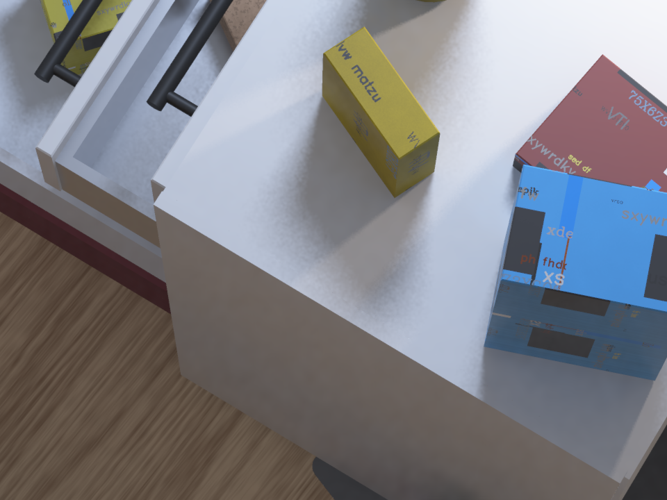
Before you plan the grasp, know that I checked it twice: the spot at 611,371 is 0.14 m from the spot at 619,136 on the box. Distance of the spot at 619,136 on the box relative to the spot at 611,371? 0.14 m
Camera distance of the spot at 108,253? 2.4 m
